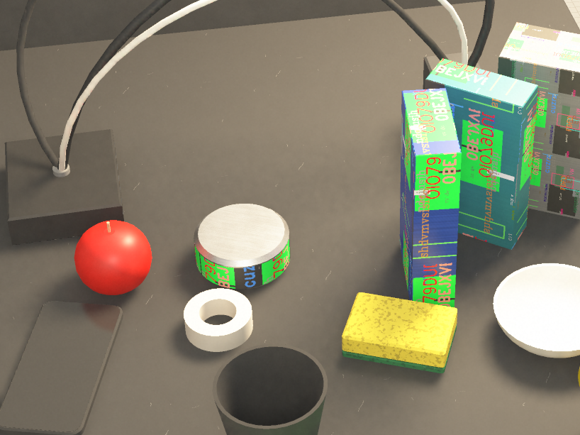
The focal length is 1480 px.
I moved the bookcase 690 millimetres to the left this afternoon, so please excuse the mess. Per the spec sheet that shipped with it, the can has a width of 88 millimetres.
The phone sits 1292 millimetres from the camera.
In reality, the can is 88 millimetres wide.
